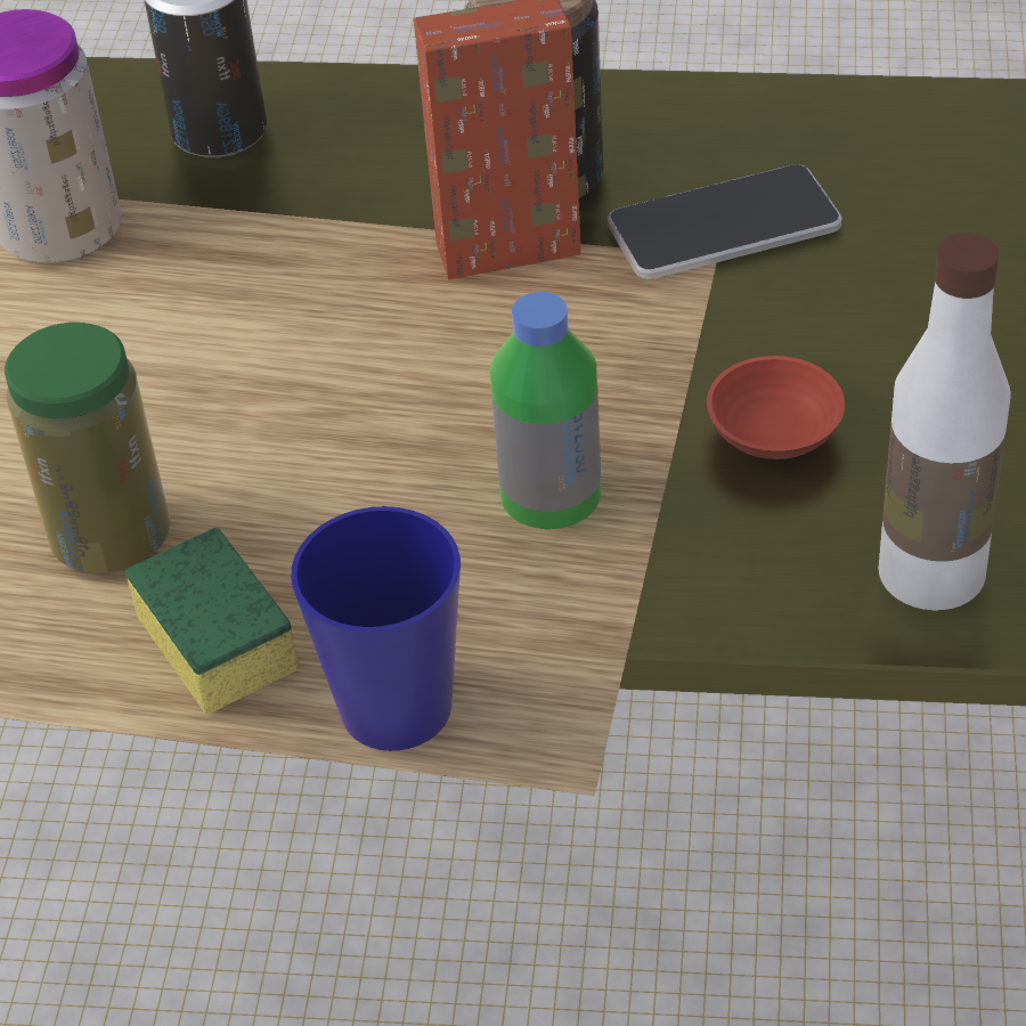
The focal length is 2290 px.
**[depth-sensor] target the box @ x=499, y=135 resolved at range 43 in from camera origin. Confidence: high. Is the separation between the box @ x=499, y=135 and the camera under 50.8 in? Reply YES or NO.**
YES

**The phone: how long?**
4.4 in

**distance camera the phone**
45.8 in

